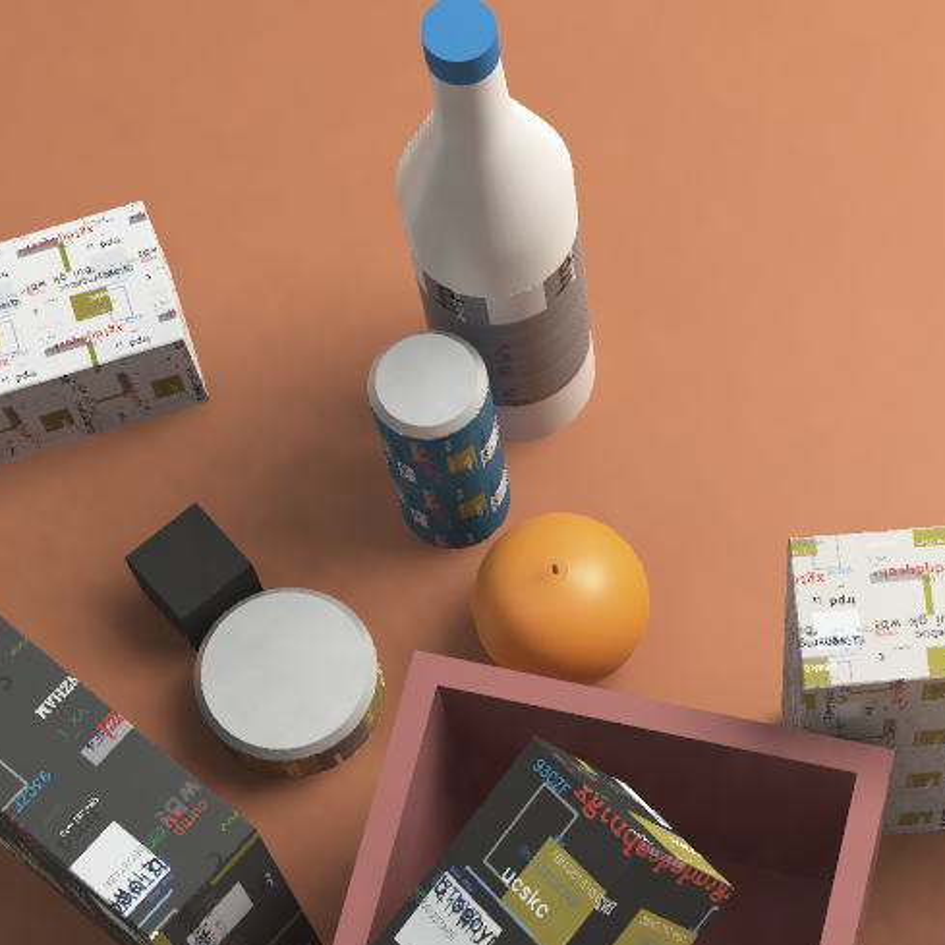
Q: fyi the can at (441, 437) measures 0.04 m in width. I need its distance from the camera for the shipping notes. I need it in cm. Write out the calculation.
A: Actual size ≈ 4.0 cm (your figure)
Opposite edges: (384, 453), (495, 425)
Size in pixels = √((495 − 384)² + (453 − 425)²) = 114 px
Focal length ≈ 2770 px
Distance from the camera = focal length × actual size / size in pixels = 2770 × 4.0 / 114 = 97.2 cm
